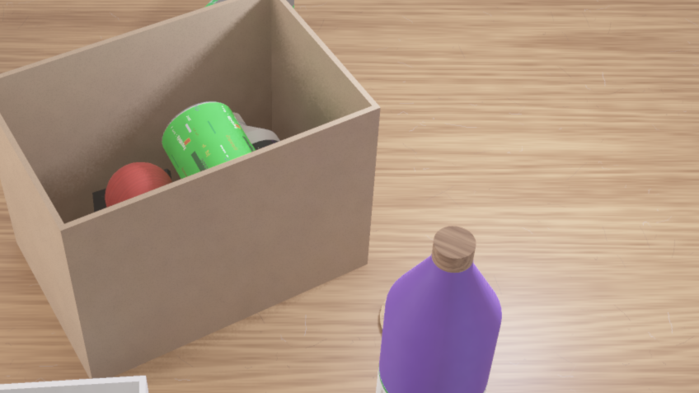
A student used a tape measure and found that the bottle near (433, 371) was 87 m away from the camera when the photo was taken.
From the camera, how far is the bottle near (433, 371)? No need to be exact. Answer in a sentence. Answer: That 87 m doesn't fit this picture. I'd estimate 87 centimeters.
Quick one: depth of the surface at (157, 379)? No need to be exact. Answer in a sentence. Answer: I'd say 111 centimeters.
